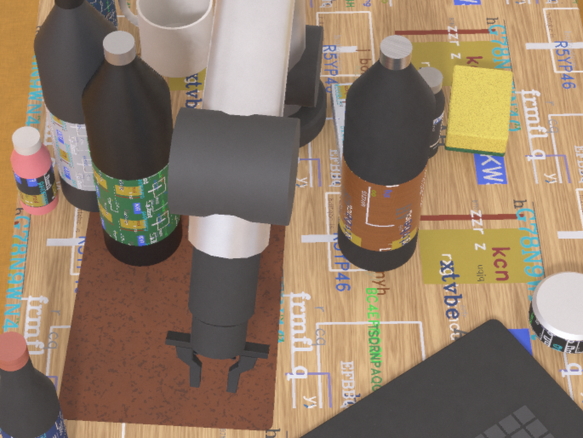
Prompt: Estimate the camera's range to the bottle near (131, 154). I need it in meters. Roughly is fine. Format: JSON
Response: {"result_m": 1.4}

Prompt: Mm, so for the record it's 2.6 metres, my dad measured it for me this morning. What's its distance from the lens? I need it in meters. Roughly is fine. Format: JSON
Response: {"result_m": 2.6}

